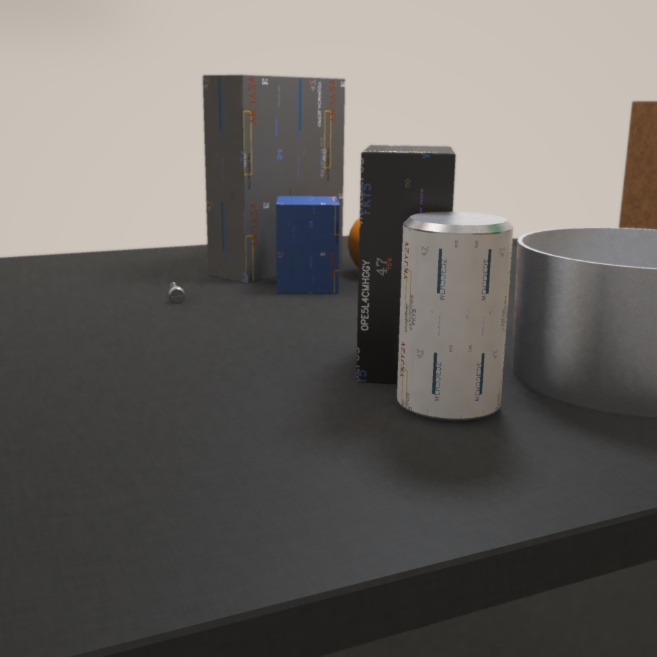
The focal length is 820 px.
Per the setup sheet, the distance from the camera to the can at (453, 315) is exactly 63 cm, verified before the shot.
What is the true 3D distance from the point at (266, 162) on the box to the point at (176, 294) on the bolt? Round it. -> approximately 24 cm
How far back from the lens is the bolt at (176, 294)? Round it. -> approximately 103 cm
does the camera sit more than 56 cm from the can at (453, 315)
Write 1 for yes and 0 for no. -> 1
